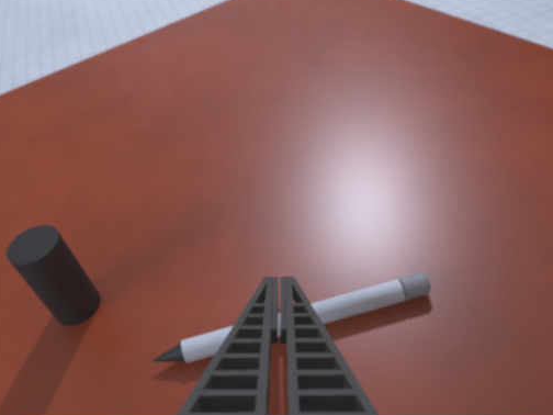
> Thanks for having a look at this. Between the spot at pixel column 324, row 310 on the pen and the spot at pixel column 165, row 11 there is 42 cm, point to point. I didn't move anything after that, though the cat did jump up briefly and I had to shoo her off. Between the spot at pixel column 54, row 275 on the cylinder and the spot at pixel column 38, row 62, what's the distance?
roughly 34.1 cm
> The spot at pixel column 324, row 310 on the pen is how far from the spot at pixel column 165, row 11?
42 cm
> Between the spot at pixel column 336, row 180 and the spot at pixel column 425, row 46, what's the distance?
roughly 16.1 cm
